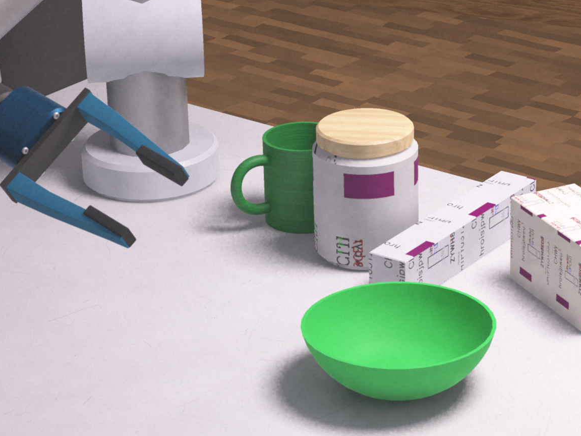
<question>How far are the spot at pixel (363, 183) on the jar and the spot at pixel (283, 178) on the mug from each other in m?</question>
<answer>Approximately 0.12 m</answer>
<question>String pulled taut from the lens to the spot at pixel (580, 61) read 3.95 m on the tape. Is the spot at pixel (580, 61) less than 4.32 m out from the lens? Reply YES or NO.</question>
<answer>YES</answer>
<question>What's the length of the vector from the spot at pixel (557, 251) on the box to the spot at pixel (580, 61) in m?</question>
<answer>Approximately 2.34 m</answer>
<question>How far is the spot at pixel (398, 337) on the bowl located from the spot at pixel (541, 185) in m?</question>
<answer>Approximately 1.85 m</answer>
